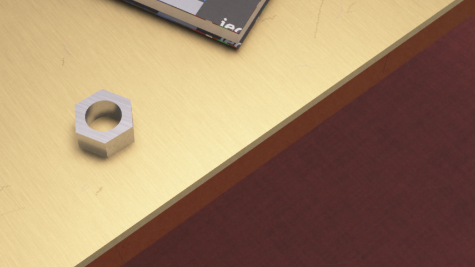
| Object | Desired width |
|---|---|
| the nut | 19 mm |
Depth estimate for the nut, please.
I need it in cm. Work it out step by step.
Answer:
Actual size ≈ 2.6 cm
Opposite edges: (75, 125), (132, 121)
Size in pixels = sqrt((132 - 75)^2 + (125 - 121)^2) = 57 px
Focal length ≈ 940 px
Distance = focal length * actual size / size in pixels = 940 * 2.6 / 57 = 42.9 cm
